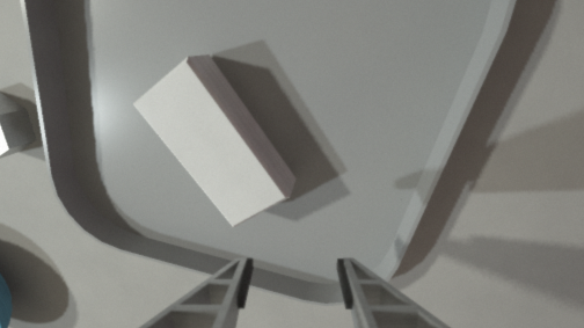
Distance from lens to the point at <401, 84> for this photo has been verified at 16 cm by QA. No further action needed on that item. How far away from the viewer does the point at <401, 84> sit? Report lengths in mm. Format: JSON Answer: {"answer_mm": 160}
